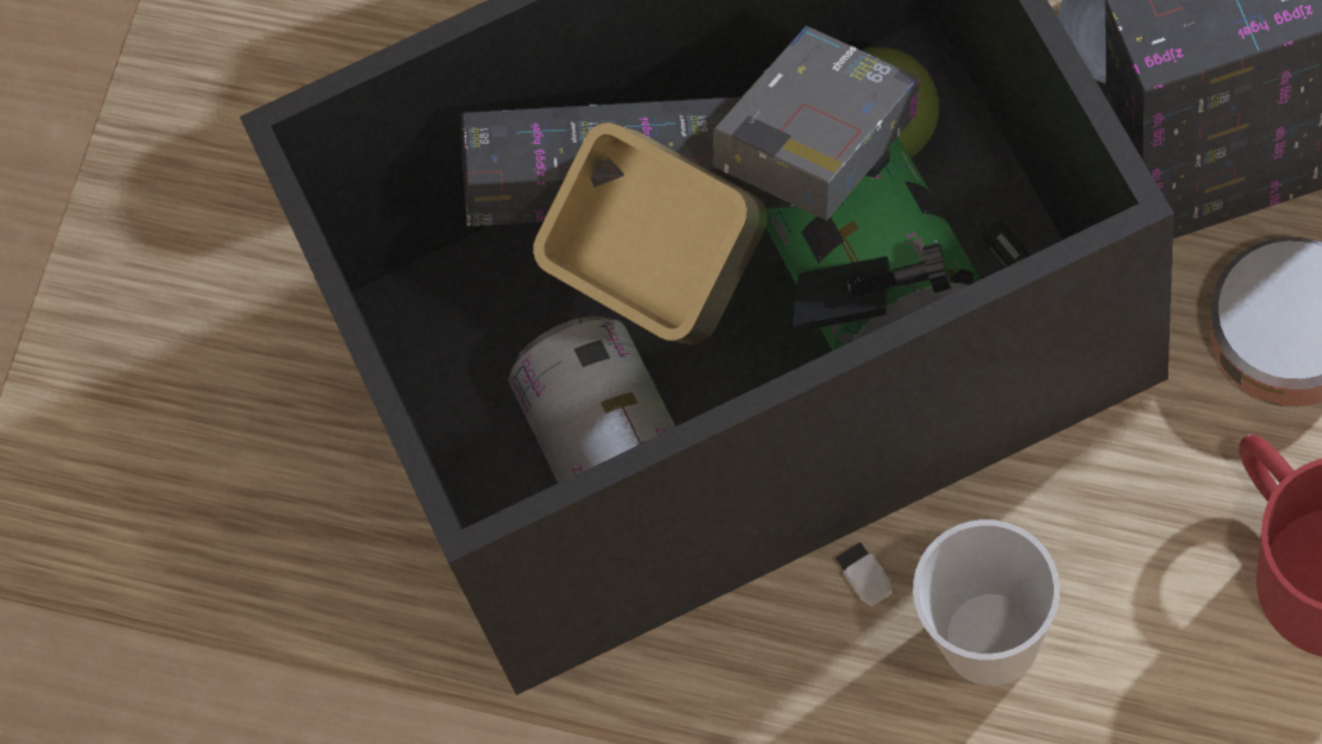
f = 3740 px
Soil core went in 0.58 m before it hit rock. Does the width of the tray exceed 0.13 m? No.
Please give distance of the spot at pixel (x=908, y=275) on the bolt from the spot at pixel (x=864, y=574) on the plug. Approx. 0.18 m.
